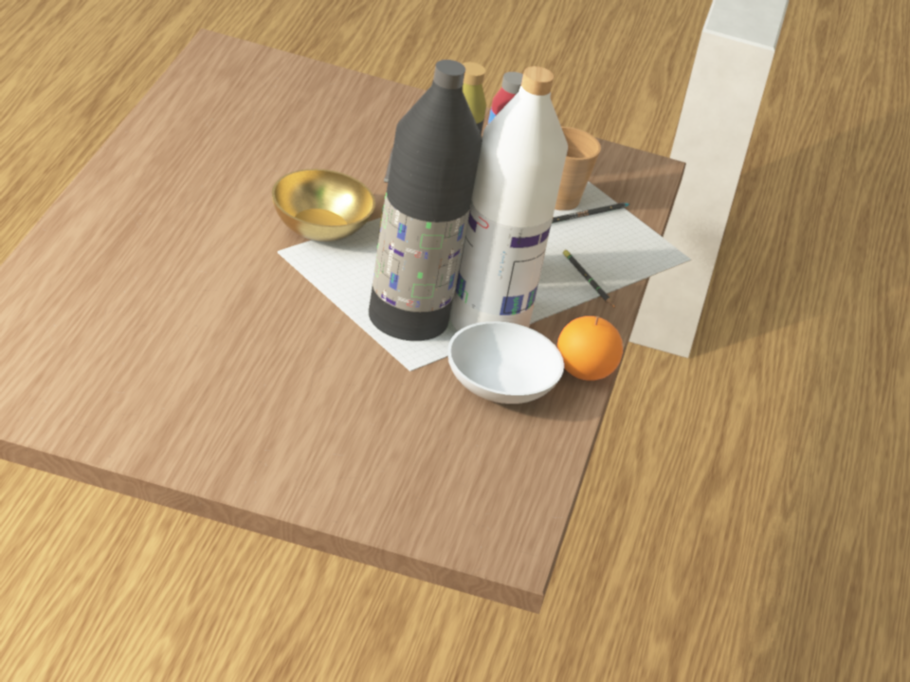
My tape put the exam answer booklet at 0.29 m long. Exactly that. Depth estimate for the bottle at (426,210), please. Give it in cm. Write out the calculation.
Real size ≈ 8.6 cm
Endpoints: (386, 193), (469, 207)
Size in the image = √((469 − 386)² + (207 − 193)²) = 84 px
Focal length ≈ 1930 px
Distance from the camera = focal length × real size / size in the image = 1930 × 8.6 / 84 = 197.6 cm
